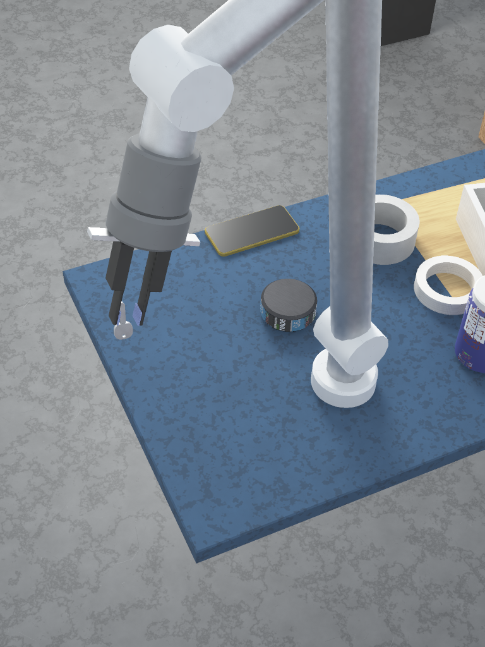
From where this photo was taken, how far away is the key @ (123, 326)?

Seen from the camera, the key @ (123, 326) lies at a depth of 109.5cm.

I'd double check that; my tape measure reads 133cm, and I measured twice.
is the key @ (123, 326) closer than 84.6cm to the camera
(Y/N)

N

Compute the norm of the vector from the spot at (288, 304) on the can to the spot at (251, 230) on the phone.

Taking depth into account, the spot at (288, 304) on the can and the spot at (251, 230) on the phone are 24cm apart.

